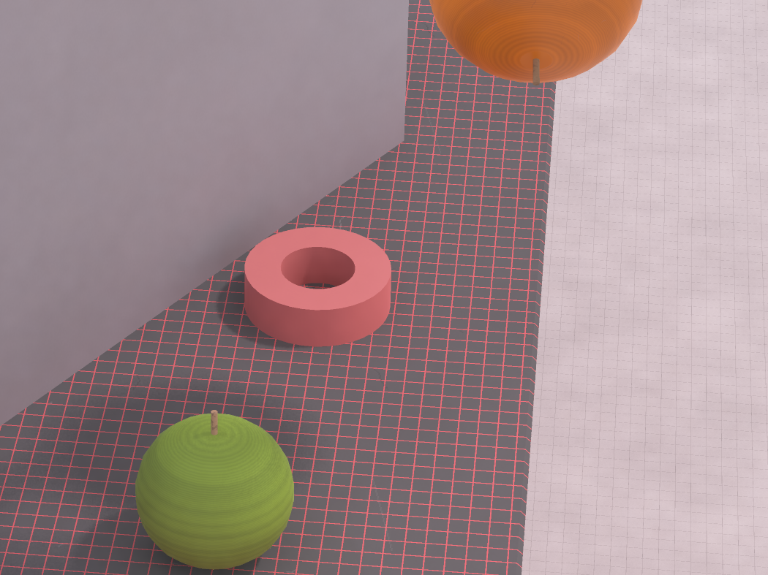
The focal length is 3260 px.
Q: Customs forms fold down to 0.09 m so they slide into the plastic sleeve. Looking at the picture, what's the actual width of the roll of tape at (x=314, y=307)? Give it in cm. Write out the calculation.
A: Depth ≈ 138.4 cm
Edges: (244, 286), (390, 286)
Span in pixels = 390 - 244 = 146 px
Actual span = depth * span in pixels / focal length = 138.4 * 146 / 3260 = 6.2 cm
